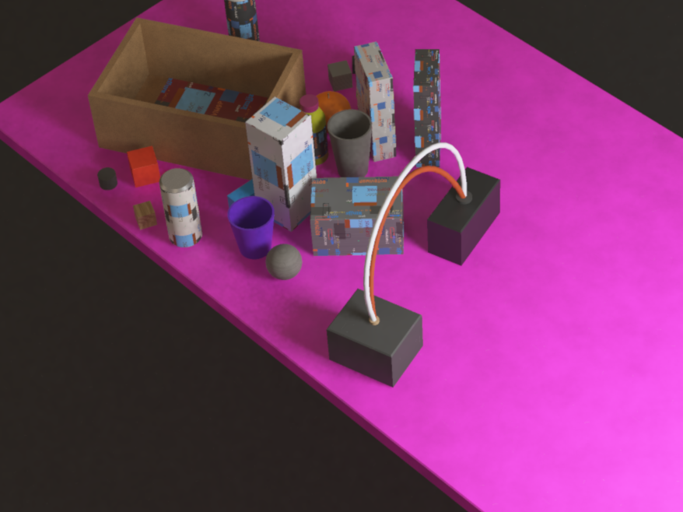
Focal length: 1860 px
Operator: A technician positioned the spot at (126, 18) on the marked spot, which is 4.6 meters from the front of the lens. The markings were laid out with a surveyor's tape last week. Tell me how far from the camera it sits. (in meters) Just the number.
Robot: 4.6
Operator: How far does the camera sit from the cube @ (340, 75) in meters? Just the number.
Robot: 3.17
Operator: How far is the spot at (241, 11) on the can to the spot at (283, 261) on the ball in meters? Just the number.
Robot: 0.53
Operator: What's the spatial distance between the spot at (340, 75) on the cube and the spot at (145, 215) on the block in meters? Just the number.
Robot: 0.44
